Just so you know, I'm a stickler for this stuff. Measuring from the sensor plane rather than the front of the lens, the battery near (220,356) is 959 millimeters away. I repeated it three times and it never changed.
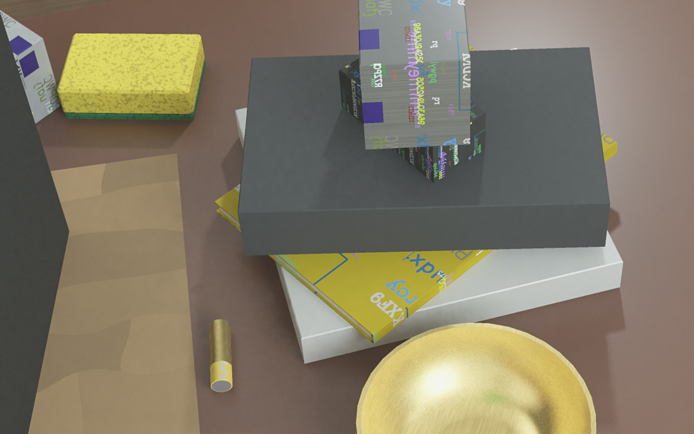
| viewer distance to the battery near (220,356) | 959 millimeters |
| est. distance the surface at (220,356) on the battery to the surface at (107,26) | 368 millimeters |
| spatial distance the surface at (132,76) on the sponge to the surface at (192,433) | 313 millimeters |
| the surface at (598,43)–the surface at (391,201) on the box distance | 299 millimeters |
